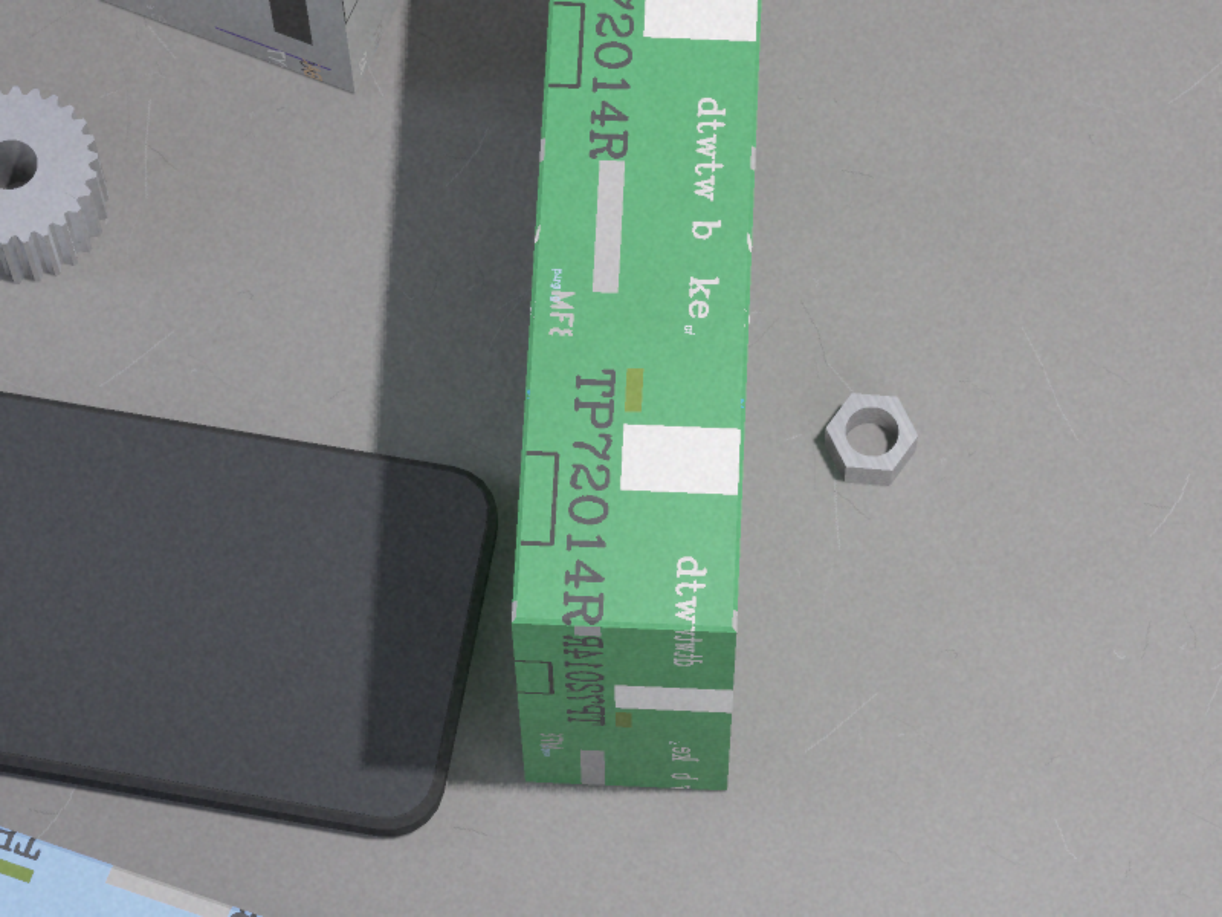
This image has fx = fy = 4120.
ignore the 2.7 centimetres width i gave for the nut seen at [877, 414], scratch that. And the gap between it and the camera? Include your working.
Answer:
Real size ≈ 1.8 cm
Opposite edges: (825, 435), (915, 443)
Size in the image = √((915 - 825)² + (443 - 435)²) = 90 px
Distance = focal length · real size / size in the image = 4120 · 1.8 / 90 = 82.4 cm
